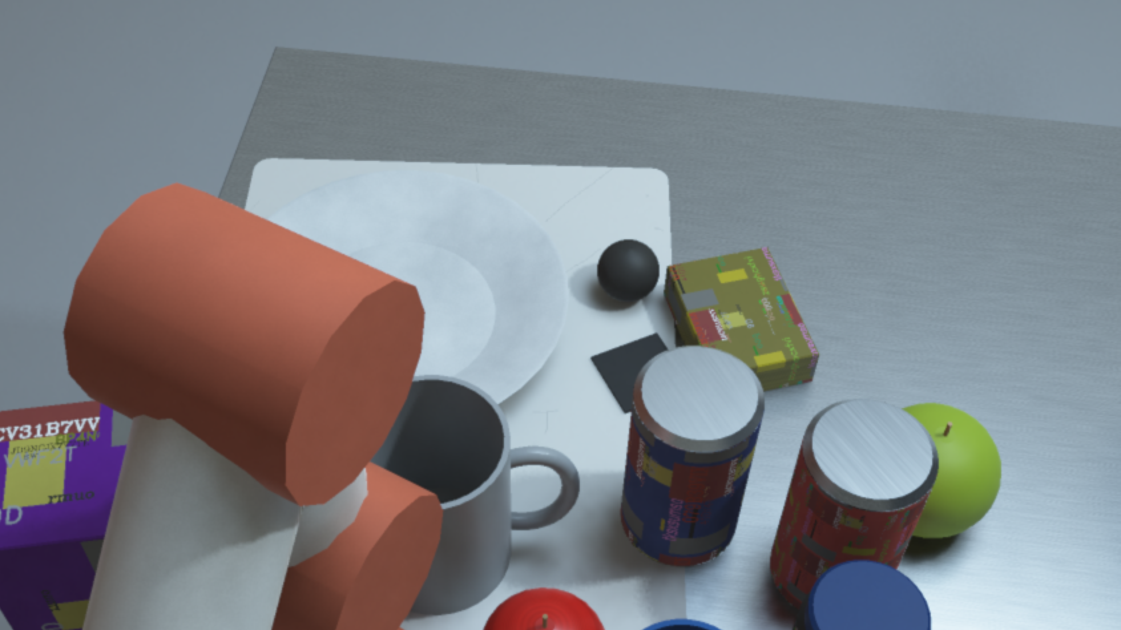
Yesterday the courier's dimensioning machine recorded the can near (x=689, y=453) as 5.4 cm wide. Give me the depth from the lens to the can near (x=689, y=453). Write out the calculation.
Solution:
Real size ≈ 5.4 cm (from the question)
Edges: (628, 444), (749, 468)
Apparent size = √((749 - 628)² + (468 - 444)²) = 123 px
Focal length ≈ 1390 px
Distance from the camera = focal length · real size / apparent size = 1390 · 5.4 / 123 = 61.0 cm
